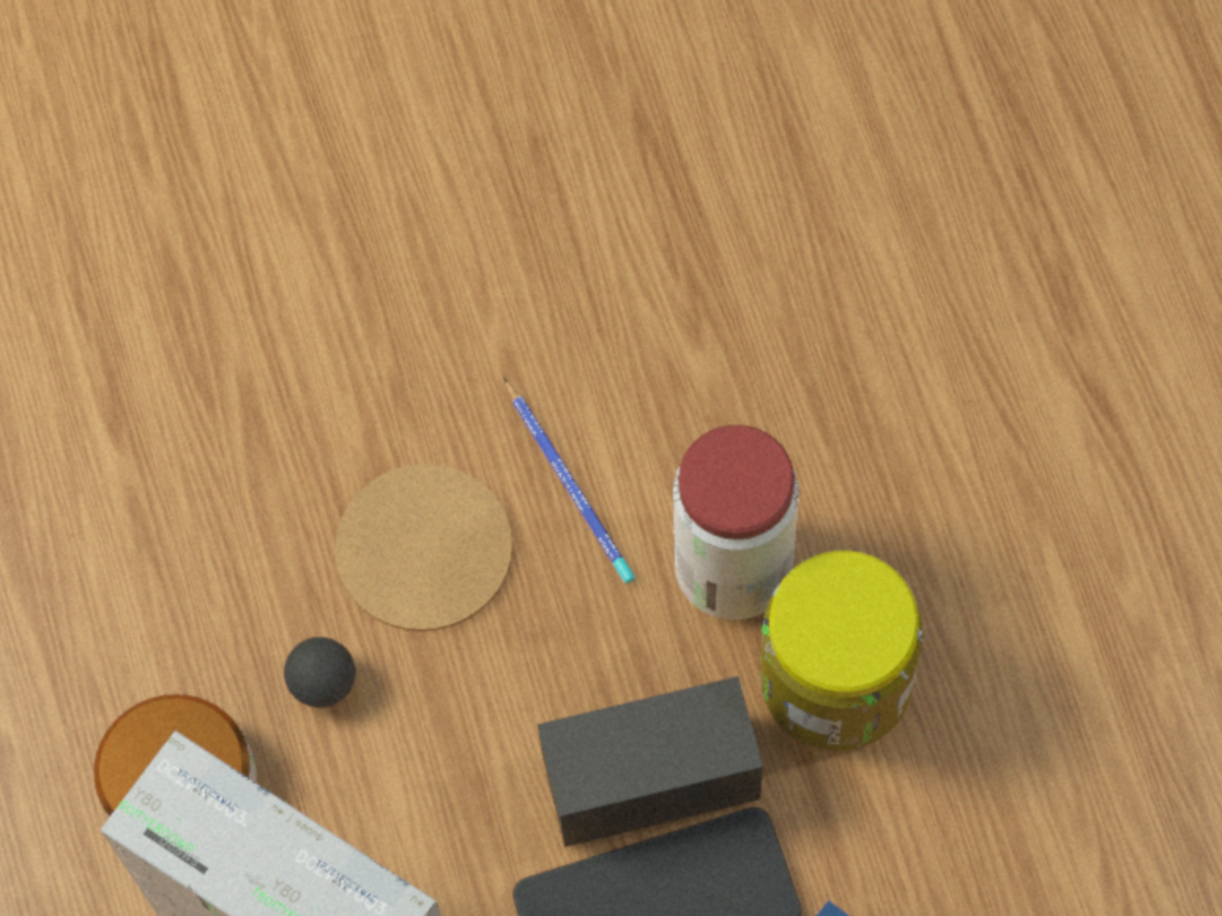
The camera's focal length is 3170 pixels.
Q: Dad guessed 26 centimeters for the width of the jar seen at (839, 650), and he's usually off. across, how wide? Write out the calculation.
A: Depth ≈ 169.1 cm
Edges: (761, 646), (919, 654)
Size in the image = √((919 - 761)² + (654 - 646)²) = 158 px
Physical size = depth · size in the image / focal length = 169.1 · 158 / 3170 = 8.4 cm
